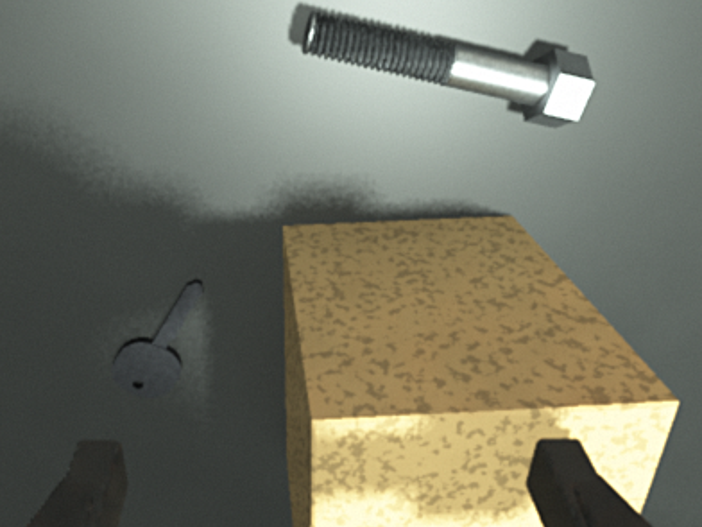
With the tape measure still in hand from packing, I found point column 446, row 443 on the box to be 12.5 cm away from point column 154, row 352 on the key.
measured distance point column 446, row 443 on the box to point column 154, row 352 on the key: 12.5 cm
